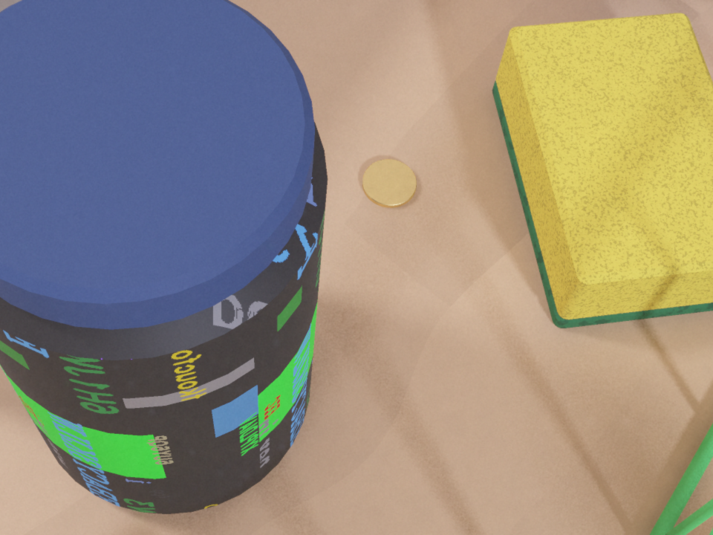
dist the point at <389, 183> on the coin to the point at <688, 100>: 9.9cm.
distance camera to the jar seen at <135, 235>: 19.4cm.
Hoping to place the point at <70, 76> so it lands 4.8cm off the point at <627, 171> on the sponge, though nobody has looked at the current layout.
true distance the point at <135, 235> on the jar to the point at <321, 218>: 4.3cm.
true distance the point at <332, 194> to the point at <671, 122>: 11.1cm.
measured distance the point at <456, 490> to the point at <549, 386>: 4.5cm.
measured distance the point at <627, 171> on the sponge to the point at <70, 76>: 18.7cm.
